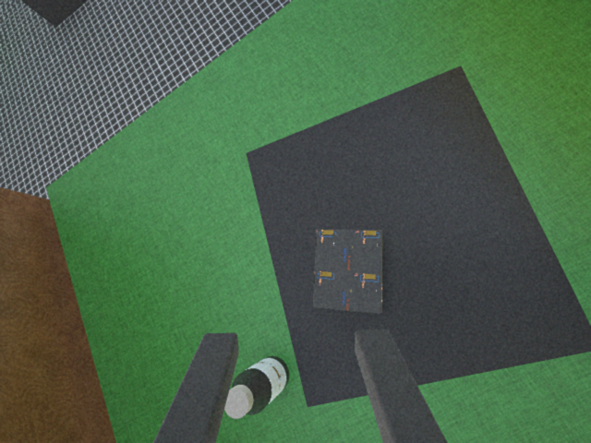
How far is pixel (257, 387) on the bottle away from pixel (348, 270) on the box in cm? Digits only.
17.6
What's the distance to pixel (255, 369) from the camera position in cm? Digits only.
37.8
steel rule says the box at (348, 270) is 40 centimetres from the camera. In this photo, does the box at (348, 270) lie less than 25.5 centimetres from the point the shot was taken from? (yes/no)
No.
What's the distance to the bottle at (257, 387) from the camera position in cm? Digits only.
35.6
